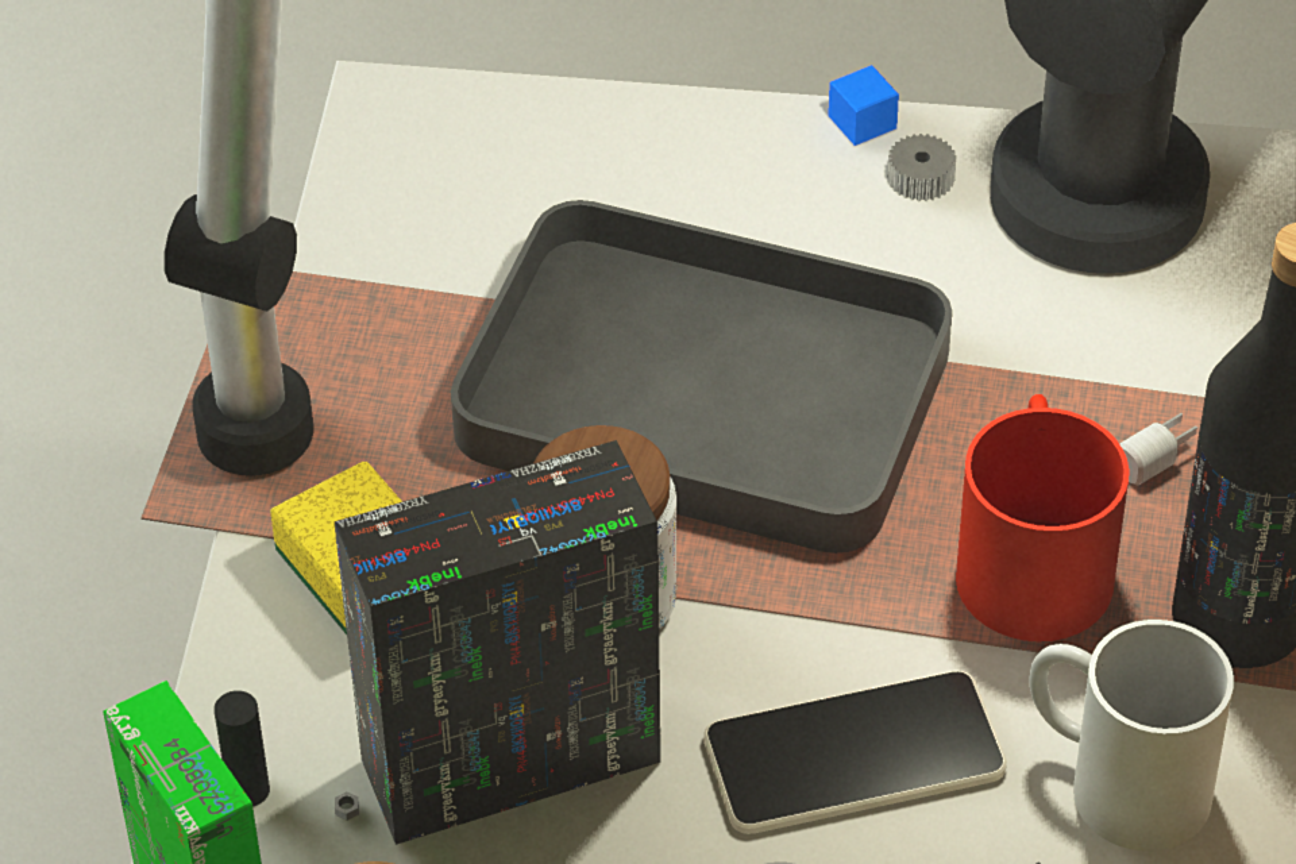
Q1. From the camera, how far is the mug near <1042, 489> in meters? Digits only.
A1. 2.08

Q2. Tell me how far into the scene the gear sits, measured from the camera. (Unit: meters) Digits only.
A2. 2.28

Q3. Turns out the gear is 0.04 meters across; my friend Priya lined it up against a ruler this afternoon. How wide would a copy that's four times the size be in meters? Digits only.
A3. 0.16

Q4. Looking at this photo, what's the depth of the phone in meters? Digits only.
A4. 1.87

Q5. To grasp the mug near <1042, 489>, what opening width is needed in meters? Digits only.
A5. 0.08

